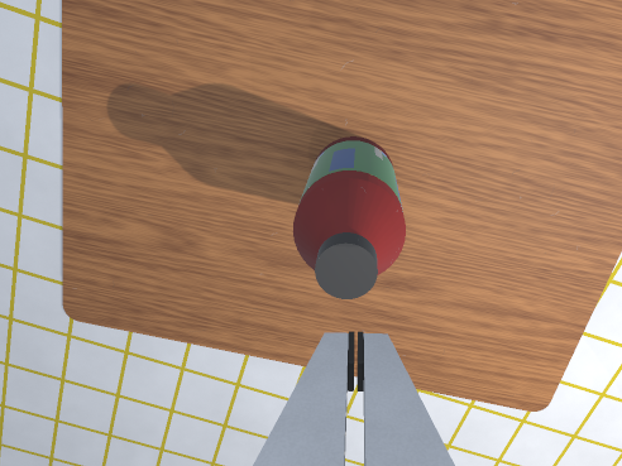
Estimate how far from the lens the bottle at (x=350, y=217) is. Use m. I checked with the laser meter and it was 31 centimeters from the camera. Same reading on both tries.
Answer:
0.31 m
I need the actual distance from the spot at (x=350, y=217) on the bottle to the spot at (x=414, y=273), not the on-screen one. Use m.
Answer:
0.222 m
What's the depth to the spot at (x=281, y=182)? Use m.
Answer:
0.484 m
